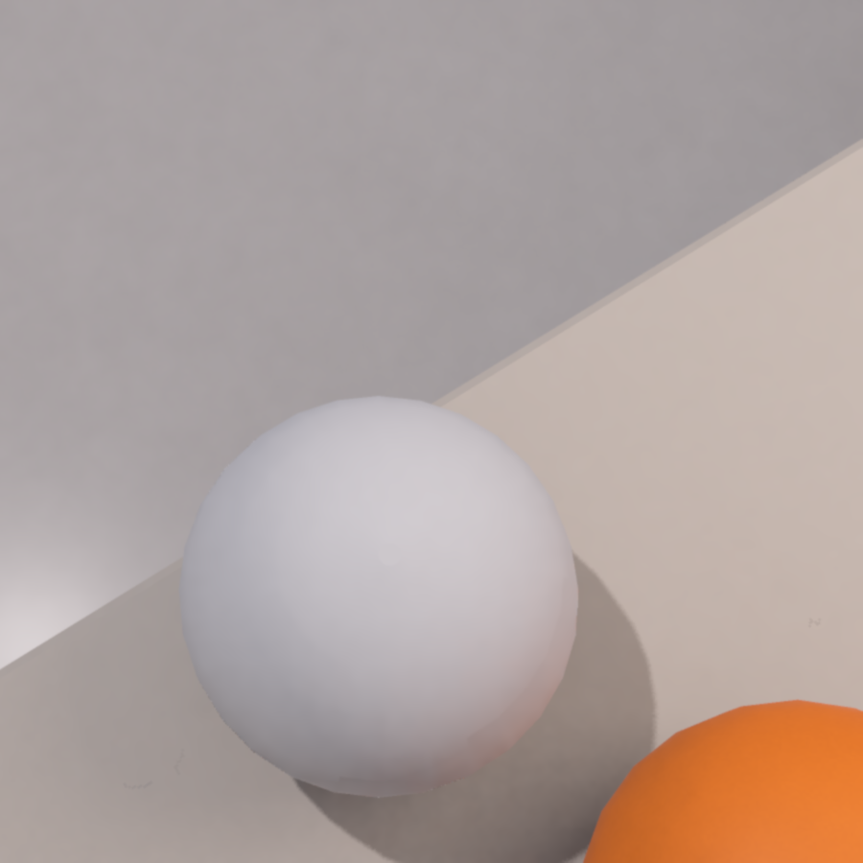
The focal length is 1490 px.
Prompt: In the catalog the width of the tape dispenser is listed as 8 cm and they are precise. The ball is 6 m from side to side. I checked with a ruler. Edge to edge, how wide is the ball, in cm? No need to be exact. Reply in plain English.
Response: I think there's been a mix-up: it looks like 6 cm, not 6 m.

